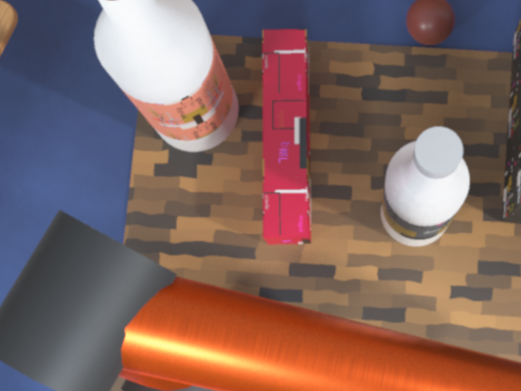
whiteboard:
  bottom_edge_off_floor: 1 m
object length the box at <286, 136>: 0.181 m
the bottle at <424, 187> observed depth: 0.625 m
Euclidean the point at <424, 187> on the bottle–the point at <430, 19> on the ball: 0.225 m
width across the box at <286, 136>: 0.039 m
